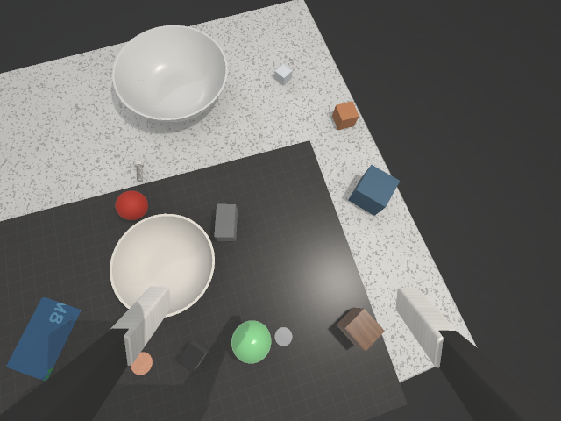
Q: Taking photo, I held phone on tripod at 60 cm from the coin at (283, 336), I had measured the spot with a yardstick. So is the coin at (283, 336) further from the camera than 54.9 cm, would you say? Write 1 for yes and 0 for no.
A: 1
